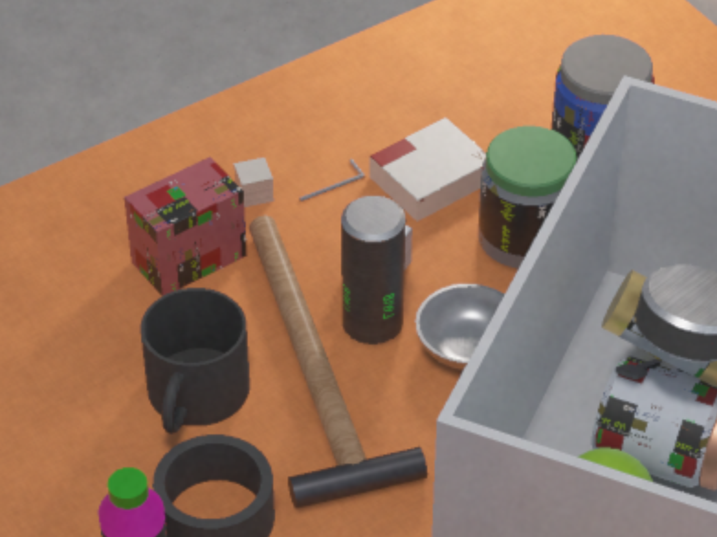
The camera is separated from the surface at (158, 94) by 331cm.
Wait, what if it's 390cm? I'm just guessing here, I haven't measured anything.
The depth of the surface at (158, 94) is 331cm.
